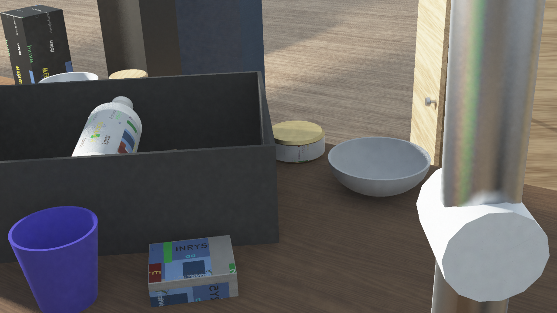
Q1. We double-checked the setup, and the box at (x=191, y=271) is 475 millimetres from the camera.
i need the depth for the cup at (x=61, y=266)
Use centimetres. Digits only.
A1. 44.2

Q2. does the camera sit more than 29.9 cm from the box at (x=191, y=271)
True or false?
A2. true

